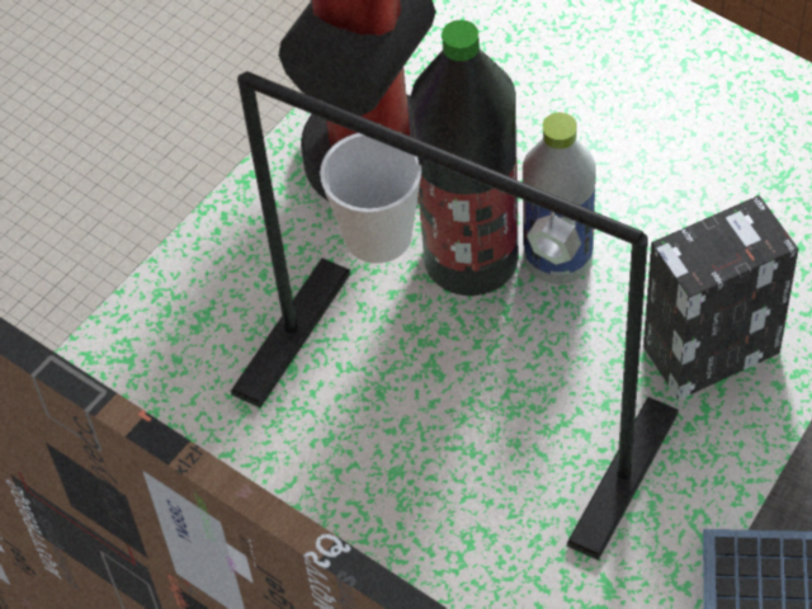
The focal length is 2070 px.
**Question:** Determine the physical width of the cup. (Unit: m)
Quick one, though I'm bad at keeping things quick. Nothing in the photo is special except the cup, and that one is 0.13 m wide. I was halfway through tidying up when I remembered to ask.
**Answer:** 0.13 m

